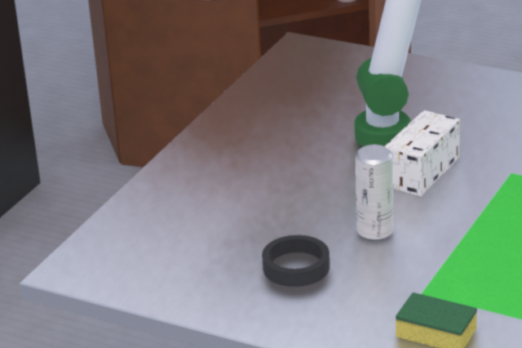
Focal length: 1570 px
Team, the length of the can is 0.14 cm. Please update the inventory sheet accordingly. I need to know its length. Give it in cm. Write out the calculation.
0.14 cm can't be right, so I'll go by the picture.
Depth ~ 225.2 cm
Endpoints: (374, 145), (374, 239)
Size in pixels = 239 - 145 = 94 px
Real size = depth * size in pixels / focal length = 225.2 * 94 / 1570 = 13.5 cm
